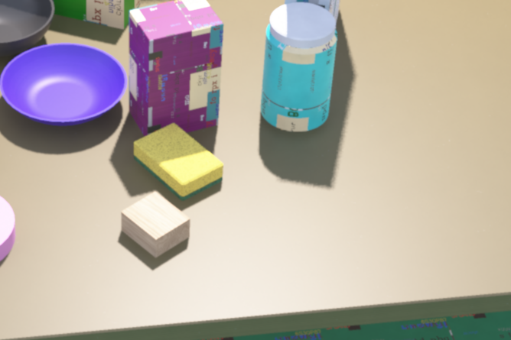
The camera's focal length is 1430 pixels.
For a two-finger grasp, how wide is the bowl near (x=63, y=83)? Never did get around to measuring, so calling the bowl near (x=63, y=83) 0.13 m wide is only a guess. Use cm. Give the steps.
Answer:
Depth ≈ 180.8 cm
Endpoints: (0, 84), (126, 84)
Size in pixels = 126 - 0 = 126 px
Physical size = depth * size in pixels / focal length = 180.8 * 126 / 1430 = 15.9 cm
